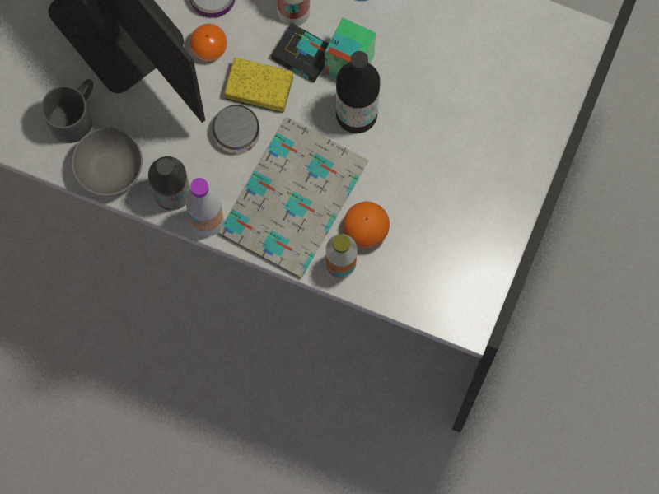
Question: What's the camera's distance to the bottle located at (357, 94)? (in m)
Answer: 3.4 metres.

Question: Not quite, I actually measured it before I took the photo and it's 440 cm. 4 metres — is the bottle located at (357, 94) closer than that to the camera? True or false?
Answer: False.

